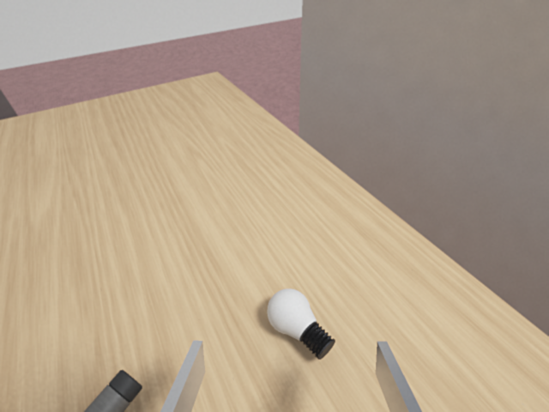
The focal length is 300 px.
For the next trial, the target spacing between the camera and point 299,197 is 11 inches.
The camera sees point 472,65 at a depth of 15 inches.
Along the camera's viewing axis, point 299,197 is 13 inches out.
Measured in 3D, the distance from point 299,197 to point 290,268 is 4 inches.
